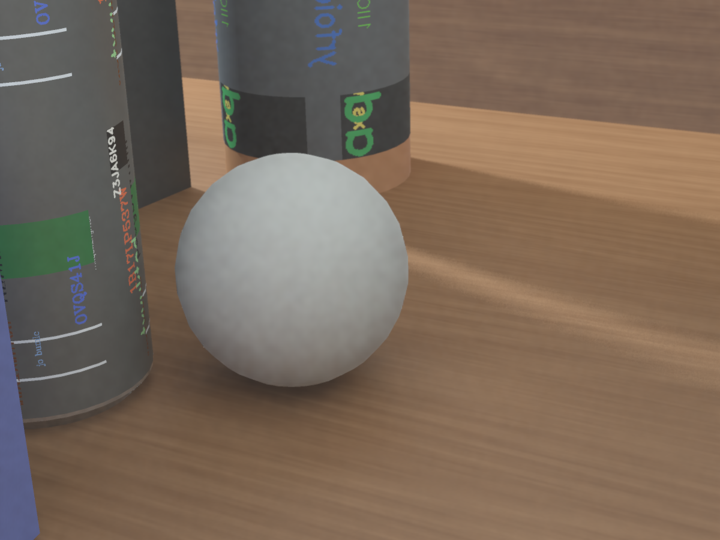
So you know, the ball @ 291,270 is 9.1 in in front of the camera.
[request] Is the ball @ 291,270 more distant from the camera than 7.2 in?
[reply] Yes
